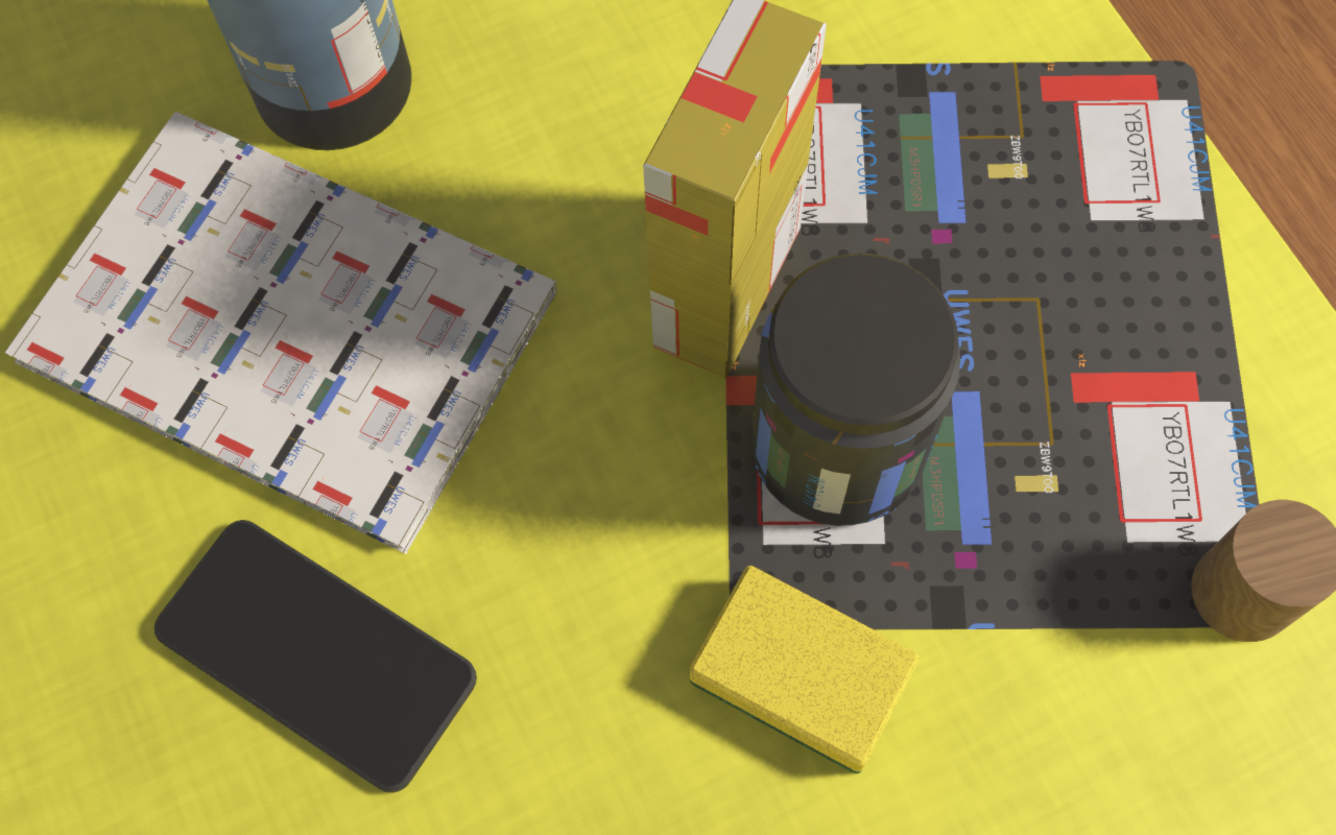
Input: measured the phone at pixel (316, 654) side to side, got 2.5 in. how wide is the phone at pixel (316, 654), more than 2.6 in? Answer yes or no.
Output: no
